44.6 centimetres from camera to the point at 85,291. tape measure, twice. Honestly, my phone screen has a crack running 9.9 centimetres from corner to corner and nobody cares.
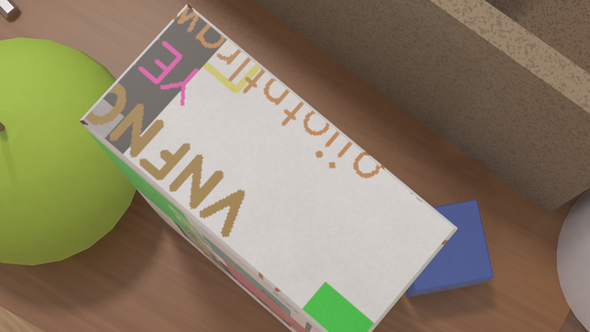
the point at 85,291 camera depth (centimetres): 44.6
